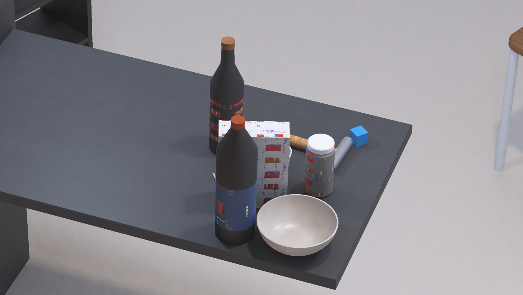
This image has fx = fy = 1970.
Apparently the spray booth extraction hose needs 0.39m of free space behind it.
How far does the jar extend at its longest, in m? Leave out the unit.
0.15
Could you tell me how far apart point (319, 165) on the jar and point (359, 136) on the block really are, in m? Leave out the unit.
0.23
